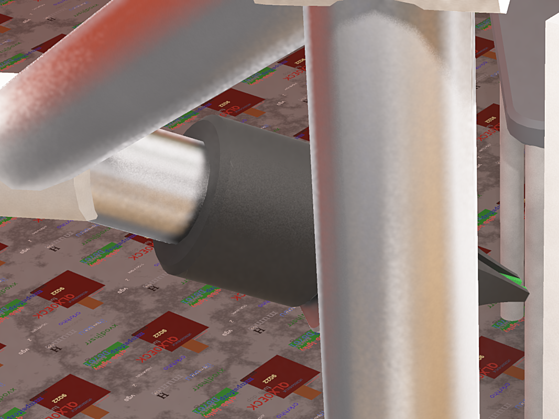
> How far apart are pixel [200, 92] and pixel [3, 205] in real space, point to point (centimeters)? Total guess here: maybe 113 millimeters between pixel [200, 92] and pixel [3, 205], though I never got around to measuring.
19.7
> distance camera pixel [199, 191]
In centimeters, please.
86.8
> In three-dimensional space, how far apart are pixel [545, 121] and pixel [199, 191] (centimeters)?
28.6
